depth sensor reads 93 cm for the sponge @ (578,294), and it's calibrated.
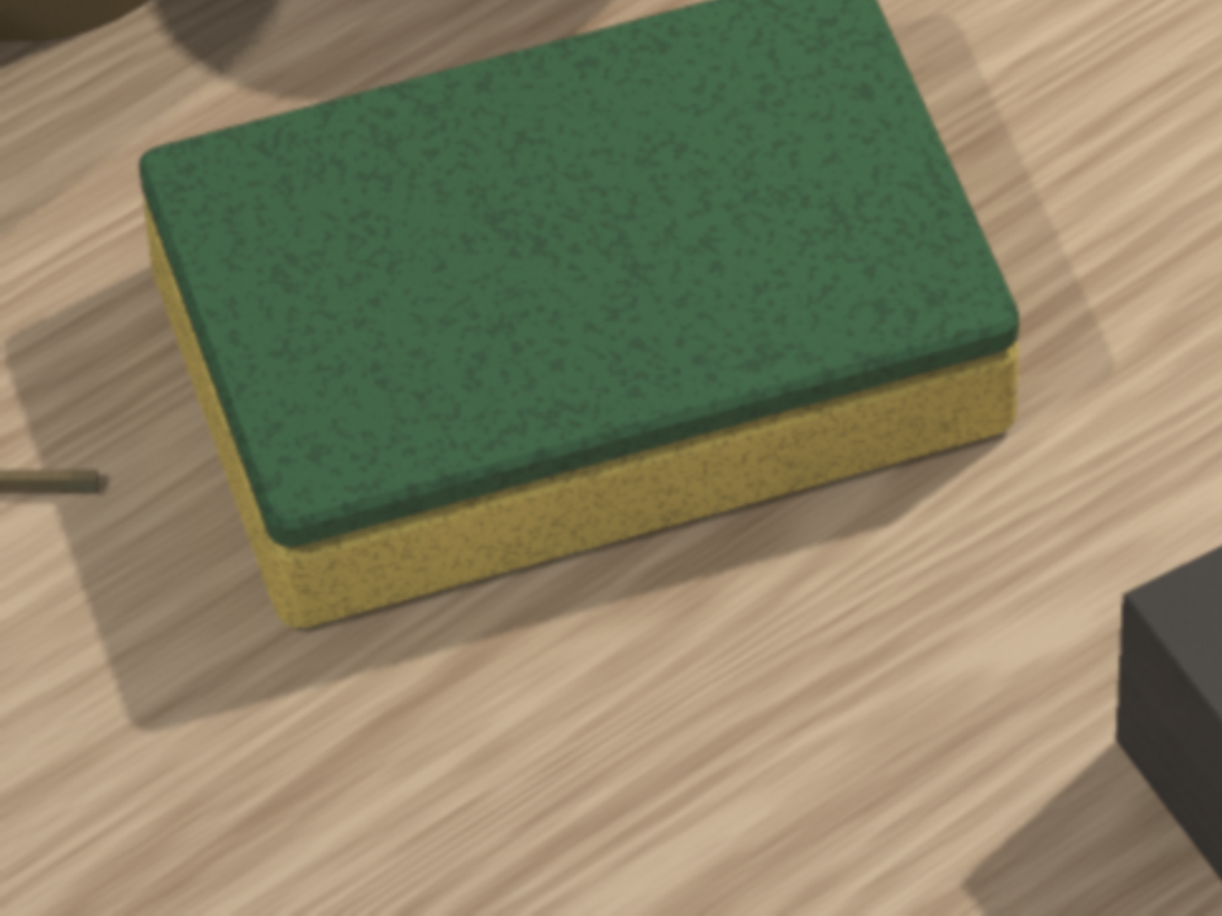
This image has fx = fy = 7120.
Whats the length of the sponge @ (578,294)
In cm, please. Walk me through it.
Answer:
Depth = 93.0 cm, as given
Endpoints: (197, 396), (960, 183)
Size in the image = √((960 − 197)² + (396 − 183)²) = 792 px
Actual size = depth × size in the image ÷ focal length = 93.0 × 792 ÷ 7120 = 10.3 cm
